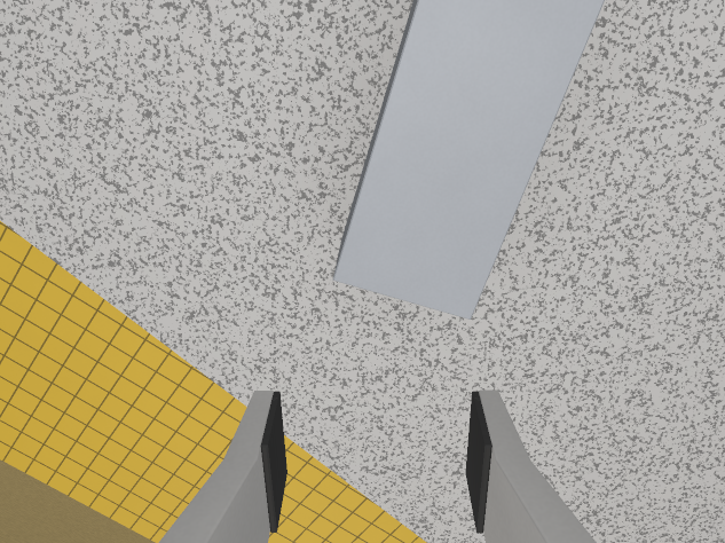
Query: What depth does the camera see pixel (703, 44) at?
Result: 173 millimeters
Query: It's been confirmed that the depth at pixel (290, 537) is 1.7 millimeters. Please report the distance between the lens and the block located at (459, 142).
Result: 153 millimeters
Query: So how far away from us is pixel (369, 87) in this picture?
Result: 182 millimeters
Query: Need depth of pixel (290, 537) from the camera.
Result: About 258 millimeters, going by the photo. Is 1.7 millimeters a typo?
